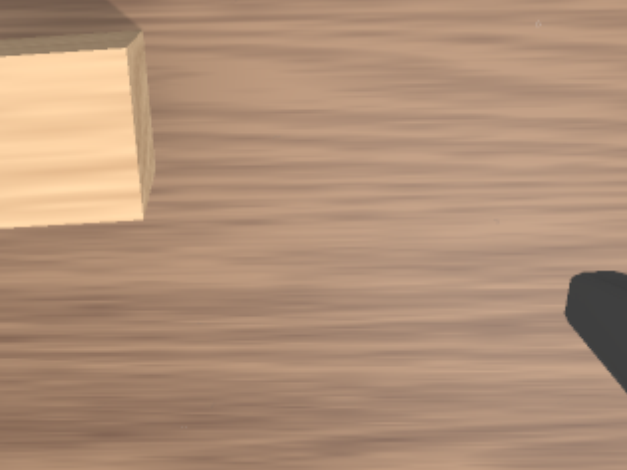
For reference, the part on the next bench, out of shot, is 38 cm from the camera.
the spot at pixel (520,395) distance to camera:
25.3 cm
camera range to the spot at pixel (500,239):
22.7 cm
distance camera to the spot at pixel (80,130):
14.9 cm
